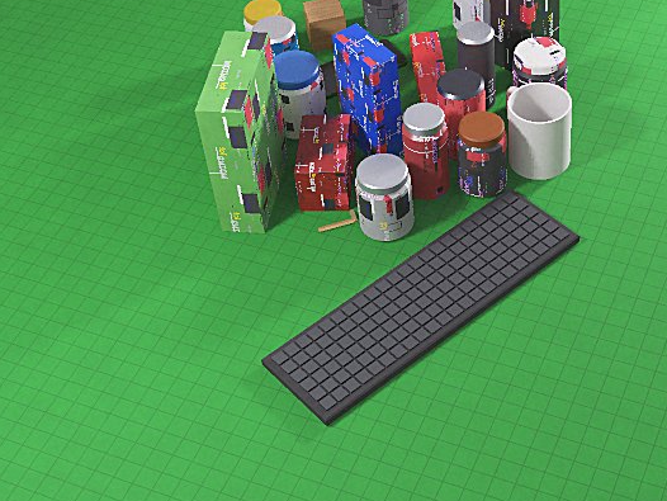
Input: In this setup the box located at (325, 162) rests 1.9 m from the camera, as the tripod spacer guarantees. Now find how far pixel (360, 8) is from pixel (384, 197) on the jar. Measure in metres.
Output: ~0.55 m
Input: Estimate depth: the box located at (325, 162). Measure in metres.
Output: 1.9 m
